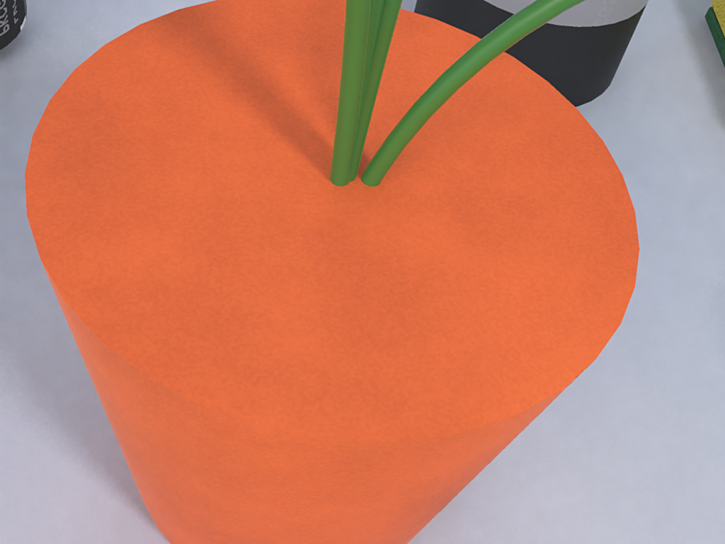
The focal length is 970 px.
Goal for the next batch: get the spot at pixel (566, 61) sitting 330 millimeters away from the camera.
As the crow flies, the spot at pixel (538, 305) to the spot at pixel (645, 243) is 183 millimeters.
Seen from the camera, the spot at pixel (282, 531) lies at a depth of 196 millimeters.
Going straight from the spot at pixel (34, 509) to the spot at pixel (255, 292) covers 117 millimeters.
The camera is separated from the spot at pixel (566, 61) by 365 millimeters.
